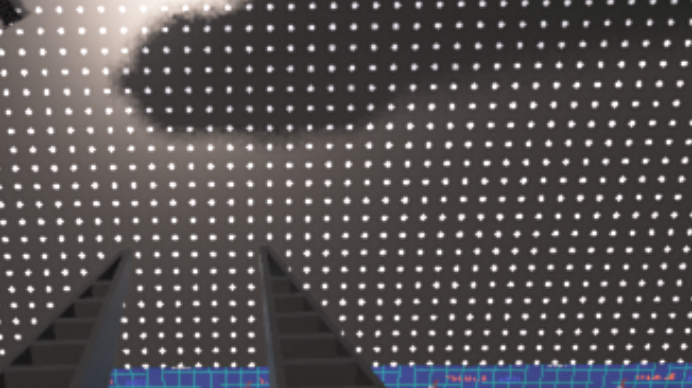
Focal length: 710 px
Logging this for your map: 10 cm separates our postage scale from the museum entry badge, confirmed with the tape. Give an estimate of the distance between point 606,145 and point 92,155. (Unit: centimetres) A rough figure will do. Around 22 cm.
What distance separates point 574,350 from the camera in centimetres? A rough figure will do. The depth is 36 cm.
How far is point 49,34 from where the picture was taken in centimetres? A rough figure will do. About 26 cm from the camera.
